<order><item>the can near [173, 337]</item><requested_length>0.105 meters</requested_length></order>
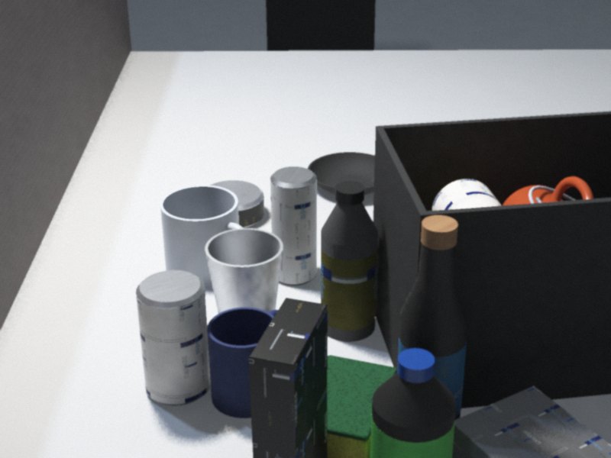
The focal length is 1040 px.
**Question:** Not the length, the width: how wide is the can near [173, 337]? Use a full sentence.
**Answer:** Edge to edge, the can near [173, 337] spans 0.064 meters.

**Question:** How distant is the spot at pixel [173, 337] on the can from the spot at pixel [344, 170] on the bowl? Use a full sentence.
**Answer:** In the real scene, the spot at pixel [344, 170] on the bowl and the spot at pixel [173, 337] on the can are separated by 0.558 meters, point to point.

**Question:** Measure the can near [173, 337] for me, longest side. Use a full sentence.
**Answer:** Along its longest axis, the can near [173, 337] measures 0.133 meters.

